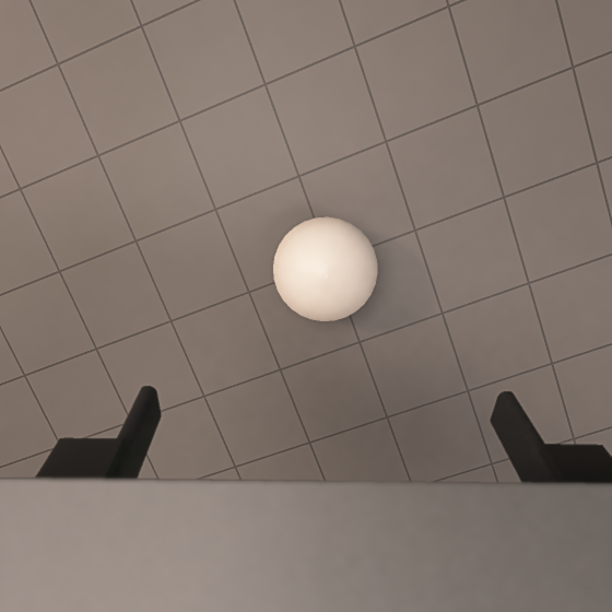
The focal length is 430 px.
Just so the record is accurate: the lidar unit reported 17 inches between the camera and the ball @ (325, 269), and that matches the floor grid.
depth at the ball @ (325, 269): 17 inches.
